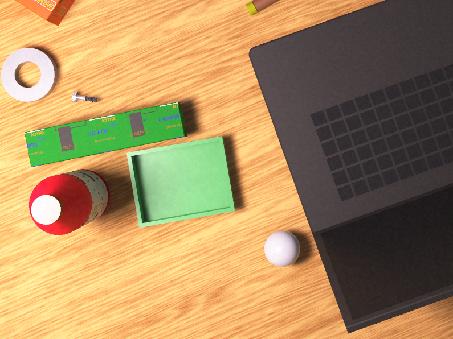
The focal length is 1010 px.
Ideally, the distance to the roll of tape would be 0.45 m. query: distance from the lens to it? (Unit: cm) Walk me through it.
Physical size ≈ 6.8 cm
Edge pixels: (1, 74), (57, 74)
Size in pixels = 57 - 1 = 56 px
Depth = focal length × physical size / size in pixels = 1010 × 6.8 / 56 = 122.6 cm
